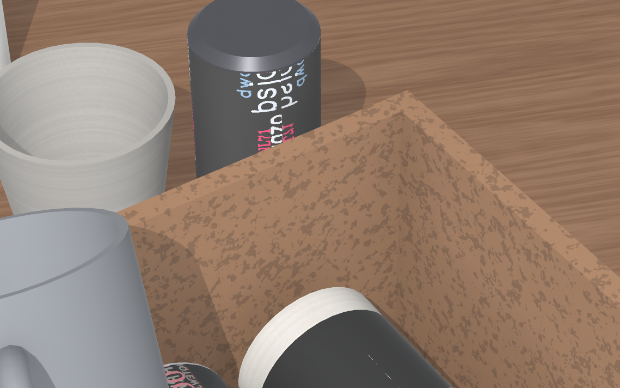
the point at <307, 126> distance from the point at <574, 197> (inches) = 6.6
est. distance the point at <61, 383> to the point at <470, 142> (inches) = 14.9
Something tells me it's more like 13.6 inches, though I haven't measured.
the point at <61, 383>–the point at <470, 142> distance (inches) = 14.9
